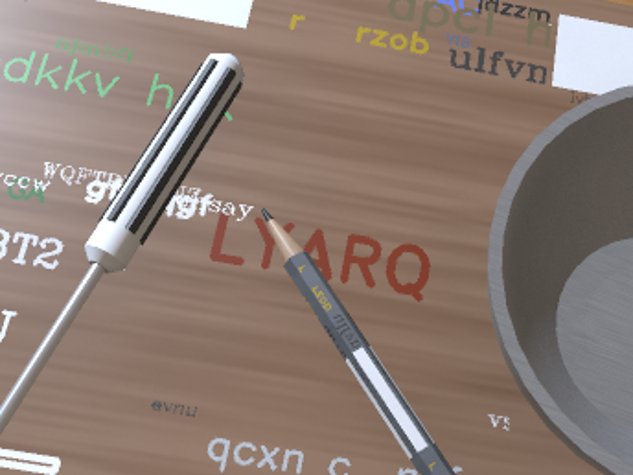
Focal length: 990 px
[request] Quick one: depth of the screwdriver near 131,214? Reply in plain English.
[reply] 24.4 cm from the camera.
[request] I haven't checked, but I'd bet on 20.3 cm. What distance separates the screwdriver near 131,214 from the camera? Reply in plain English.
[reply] It's roughly 24.4 cm from the lens.
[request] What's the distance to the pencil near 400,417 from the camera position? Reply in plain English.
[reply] I'd estimate 22.8 cm.
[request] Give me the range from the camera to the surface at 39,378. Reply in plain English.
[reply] Maybe 23.7 cm.
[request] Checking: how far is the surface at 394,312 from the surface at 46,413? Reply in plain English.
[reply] The distance is about 8.5 cm.
